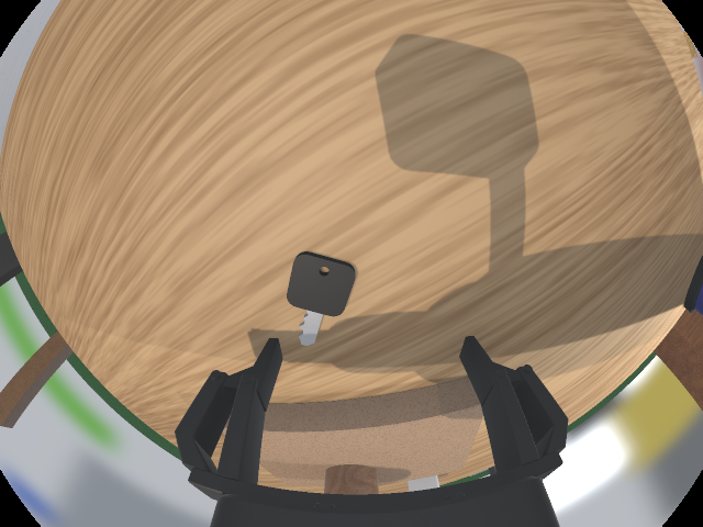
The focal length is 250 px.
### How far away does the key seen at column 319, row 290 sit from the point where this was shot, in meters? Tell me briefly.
Its depth is about 0.102 meters.

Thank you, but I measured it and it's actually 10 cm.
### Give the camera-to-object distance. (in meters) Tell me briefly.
0.1 meters from the camera.

